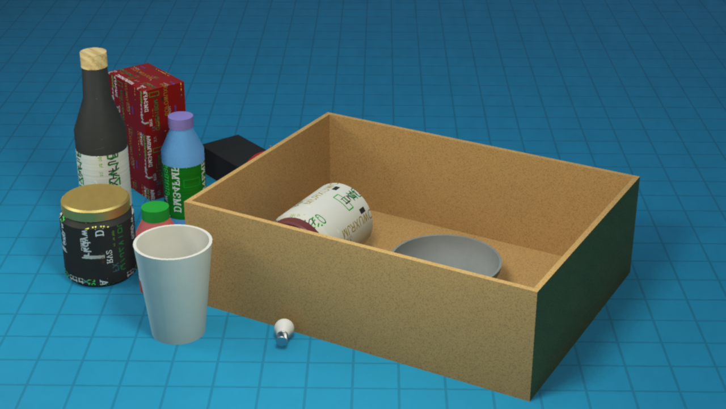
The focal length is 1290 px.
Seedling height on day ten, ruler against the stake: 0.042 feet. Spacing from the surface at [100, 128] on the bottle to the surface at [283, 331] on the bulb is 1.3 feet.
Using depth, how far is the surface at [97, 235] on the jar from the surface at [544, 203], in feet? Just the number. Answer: 1.9
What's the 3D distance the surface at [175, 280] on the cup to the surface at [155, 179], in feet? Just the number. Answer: 1.4
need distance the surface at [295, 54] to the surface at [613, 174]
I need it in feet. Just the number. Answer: 3.3
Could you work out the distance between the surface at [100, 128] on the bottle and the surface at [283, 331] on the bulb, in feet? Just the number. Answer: 1.3
